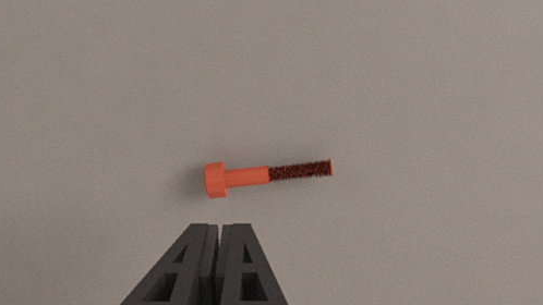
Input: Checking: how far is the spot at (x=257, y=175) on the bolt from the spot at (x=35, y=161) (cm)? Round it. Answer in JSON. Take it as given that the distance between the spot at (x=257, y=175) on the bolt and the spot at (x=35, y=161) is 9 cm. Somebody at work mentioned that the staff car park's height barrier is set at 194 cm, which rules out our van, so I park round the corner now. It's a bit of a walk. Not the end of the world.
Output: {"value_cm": 9}
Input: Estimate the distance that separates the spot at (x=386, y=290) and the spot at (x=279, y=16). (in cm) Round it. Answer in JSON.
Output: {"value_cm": 13}
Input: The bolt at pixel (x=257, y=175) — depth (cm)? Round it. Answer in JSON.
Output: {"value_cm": 19}
